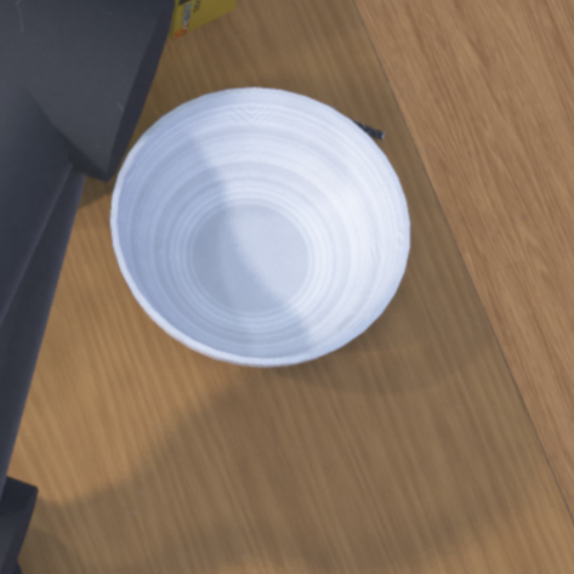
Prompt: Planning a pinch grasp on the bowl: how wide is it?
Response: about 0.15 m

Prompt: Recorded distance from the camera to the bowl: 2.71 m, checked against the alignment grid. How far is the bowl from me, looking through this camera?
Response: 2.71 m

